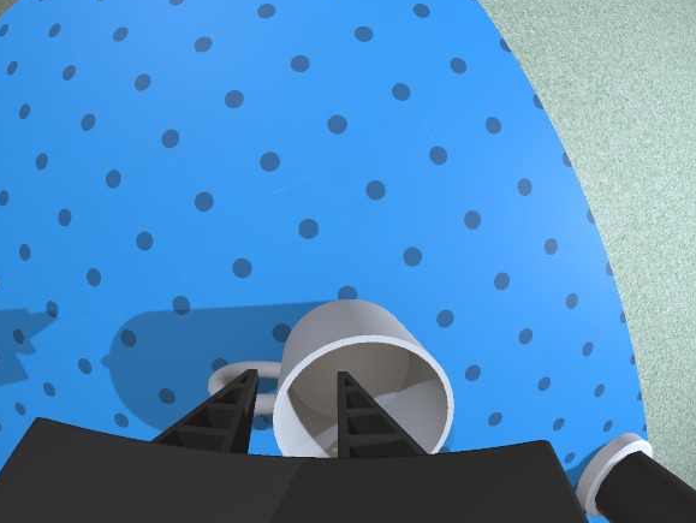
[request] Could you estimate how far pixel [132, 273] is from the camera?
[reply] 8.6 inches from the camera.
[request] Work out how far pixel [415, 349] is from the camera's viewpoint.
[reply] Roughly 6.3 inches from the viewpoint.
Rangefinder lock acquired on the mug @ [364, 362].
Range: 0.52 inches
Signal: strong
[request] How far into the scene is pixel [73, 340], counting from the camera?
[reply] 8.6 inches, roughly.
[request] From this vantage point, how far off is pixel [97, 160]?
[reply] About 8.2 inches.
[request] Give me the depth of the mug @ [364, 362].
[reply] 0.52 inches can't be right. It looks like about 9.3 inches.
